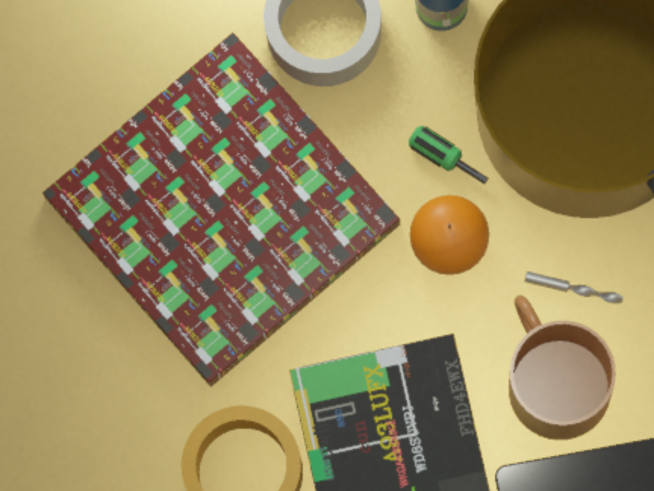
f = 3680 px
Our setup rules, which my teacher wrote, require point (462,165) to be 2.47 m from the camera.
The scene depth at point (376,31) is 3.15 m.
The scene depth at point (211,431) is 3.08 m.
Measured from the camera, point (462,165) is 3.16 m away.
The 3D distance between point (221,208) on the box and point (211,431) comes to 0.2 m.
